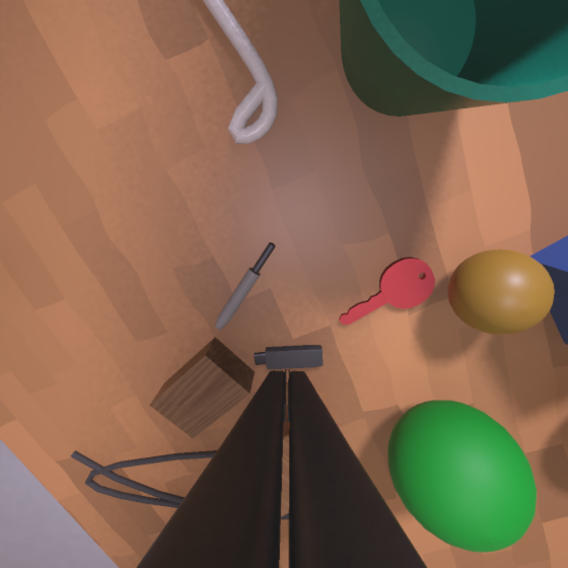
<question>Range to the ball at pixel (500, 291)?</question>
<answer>around 0.119m</answer>
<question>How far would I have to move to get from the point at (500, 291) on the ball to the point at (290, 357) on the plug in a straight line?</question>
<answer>around 0.106m</answer>
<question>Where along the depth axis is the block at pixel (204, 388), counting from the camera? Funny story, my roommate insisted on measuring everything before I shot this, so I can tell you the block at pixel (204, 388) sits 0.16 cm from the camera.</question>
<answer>About 0.161m, going by the photo. Is 0.16 cm a typo?</answer>
